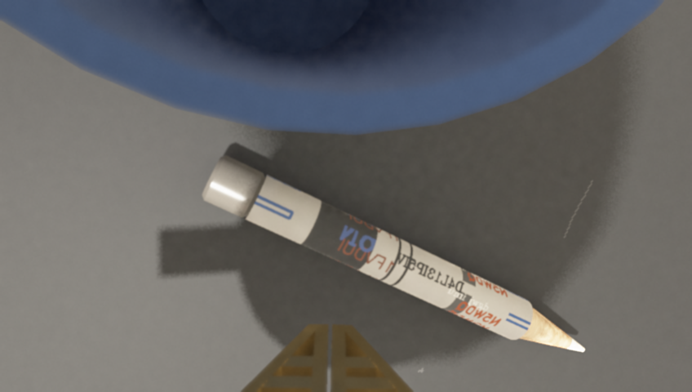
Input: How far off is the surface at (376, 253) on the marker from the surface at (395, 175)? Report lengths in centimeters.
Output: About 2.4 centimetres
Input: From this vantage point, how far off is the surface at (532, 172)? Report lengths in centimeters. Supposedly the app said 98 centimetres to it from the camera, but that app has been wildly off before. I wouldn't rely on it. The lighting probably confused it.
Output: About 14.7 centimetres
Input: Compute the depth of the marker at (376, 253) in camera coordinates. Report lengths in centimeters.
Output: About 13 centimetres
